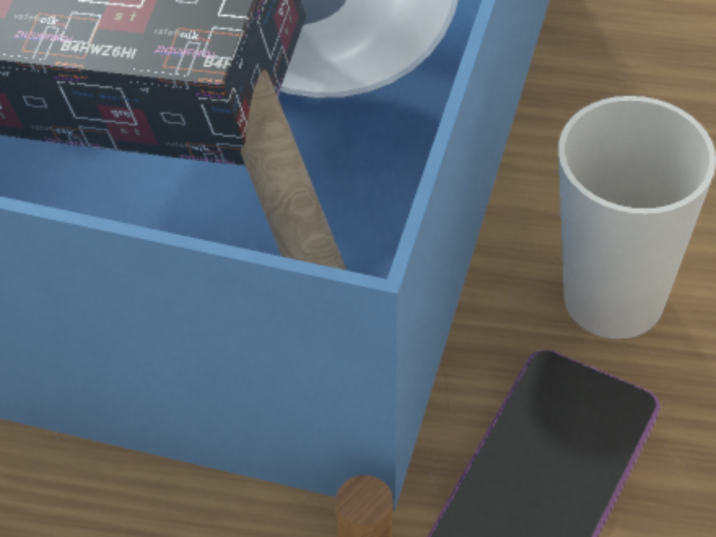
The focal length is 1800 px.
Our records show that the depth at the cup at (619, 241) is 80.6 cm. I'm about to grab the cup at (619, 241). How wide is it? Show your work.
Distance from the camera = 80.6 cm, as given
Endpoints: (562, 217), (697, 217)
Apparent size = 697 - 562 = 135 px
Physical size = distance from the camera × apparent size / focal length = 80.6 × 135 / 1800 = 6.0 cm
